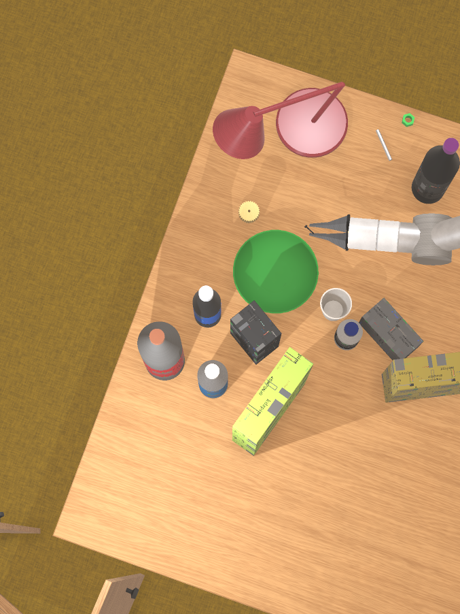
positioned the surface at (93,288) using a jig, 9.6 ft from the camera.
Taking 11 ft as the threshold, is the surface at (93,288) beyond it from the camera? No
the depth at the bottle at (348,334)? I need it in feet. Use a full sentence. The depth of the bottle at (348,334) is 6.9 ft.
